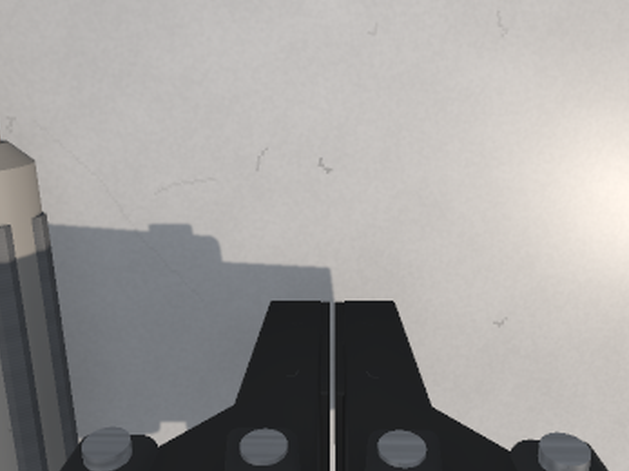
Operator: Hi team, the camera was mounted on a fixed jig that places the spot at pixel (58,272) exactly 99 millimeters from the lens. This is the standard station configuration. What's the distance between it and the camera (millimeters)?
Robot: 99 millimeters
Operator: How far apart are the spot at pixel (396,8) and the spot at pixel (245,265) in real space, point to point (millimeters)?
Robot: 45 millimeters
